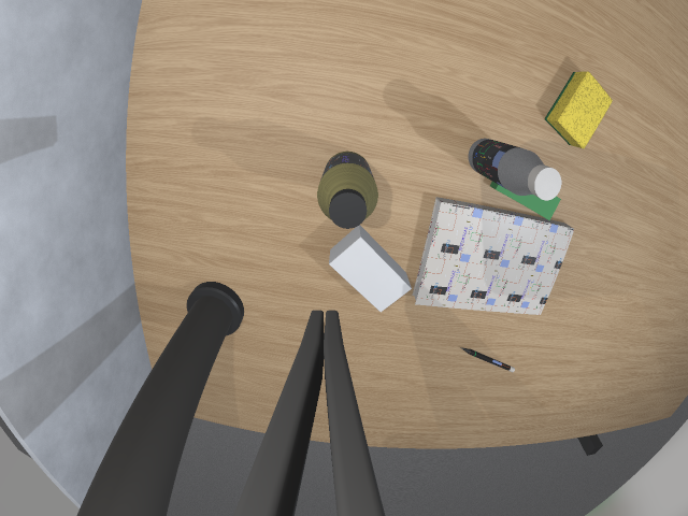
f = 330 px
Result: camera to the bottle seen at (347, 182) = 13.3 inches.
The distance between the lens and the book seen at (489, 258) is 20.2 inches.
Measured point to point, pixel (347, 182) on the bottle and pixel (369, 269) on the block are 7.4 inches apart.
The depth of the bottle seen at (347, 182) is 13.3 inches.
